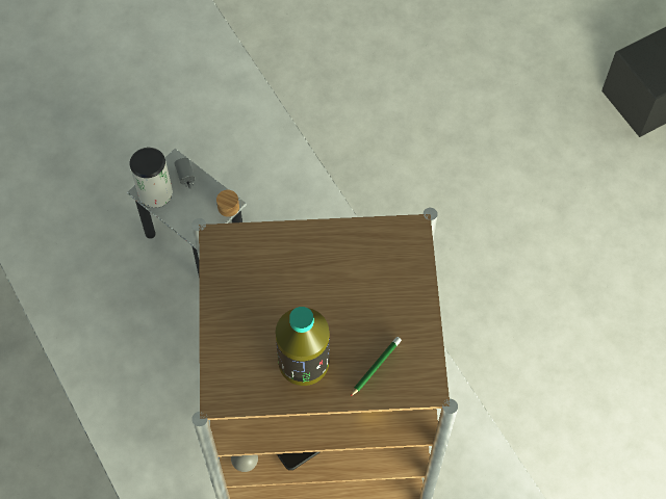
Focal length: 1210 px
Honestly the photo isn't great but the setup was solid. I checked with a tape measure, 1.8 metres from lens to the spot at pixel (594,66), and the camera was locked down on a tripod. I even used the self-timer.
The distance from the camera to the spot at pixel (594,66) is 1.8 metres.
